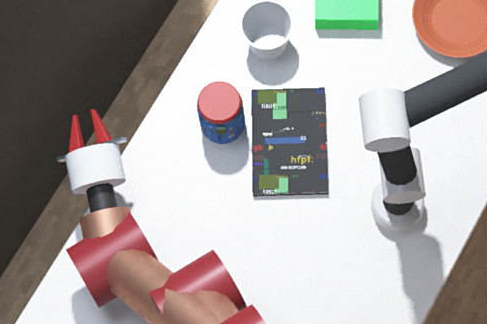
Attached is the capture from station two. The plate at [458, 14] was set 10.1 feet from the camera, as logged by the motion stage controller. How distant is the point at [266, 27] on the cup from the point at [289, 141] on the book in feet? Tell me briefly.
It comes to 0.8 feet.
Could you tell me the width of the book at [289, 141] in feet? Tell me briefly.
0.4 feet wide.
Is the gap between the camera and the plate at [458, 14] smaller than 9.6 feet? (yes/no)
No.
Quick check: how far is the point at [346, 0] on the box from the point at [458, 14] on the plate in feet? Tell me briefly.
0.7 feet
